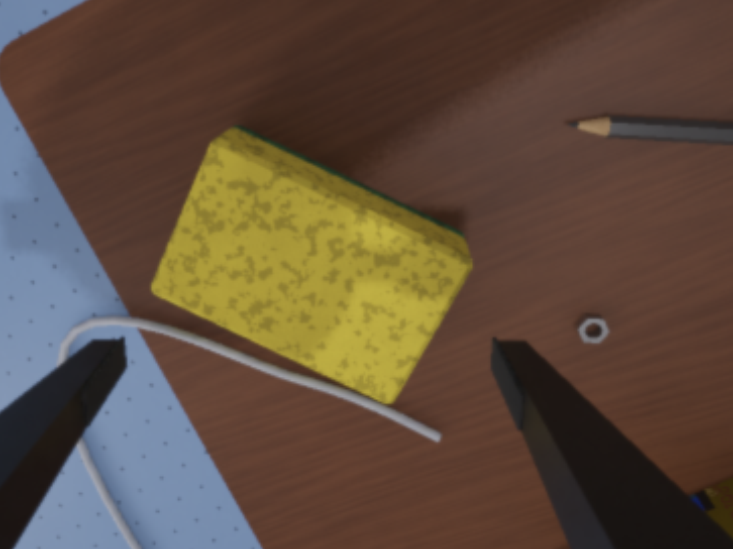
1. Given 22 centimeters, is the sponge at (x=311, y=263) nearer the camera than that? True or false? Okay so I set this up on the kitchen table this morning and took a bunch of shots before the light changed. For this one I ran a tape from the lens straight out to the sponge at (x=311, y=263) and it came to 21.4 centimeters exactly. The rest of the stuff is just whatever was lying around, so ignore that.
true
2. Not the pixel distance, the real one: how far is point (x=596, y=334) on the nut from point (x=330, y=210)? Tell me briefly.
Straight-line distance, point (x=596, y=334) on the nut to point (x=330, y=210): 10.8 centimeters.
